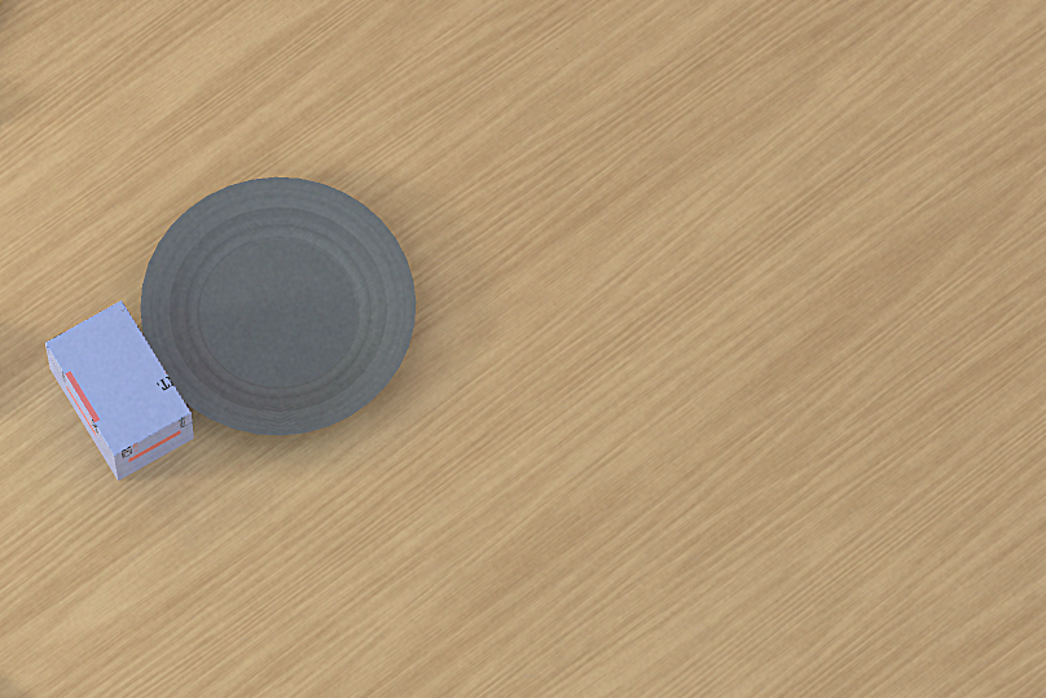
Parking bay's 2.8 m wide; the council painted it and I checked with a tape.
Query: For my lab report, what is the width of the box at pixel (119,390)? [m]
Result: 0.08 m
